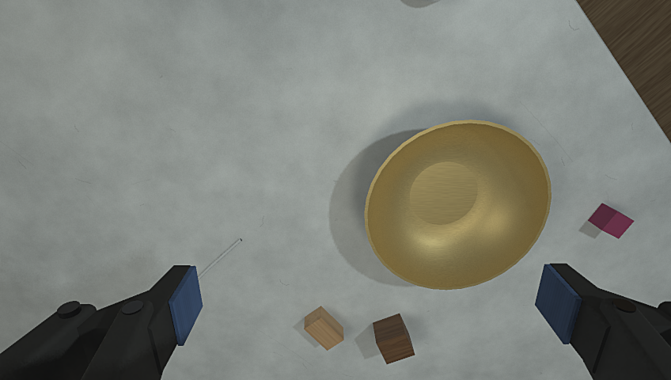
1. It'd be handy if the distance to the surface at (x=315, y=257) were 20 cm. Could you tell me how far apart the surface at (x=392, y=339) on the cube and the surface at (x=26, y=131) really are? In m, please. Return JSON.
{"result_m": 0.437}
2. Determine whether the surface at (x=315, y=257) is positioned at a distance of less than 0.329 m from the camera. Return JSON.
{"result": false}
